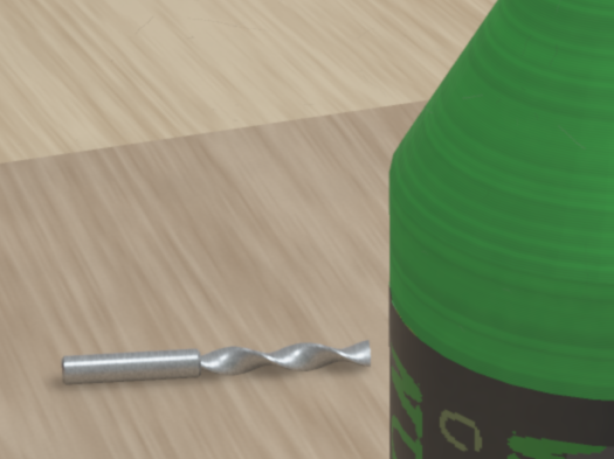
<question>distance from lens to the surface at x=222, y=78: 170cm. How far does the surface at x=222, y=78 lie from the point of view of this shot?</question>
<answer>170cm, going by the figure you gave.</answer>
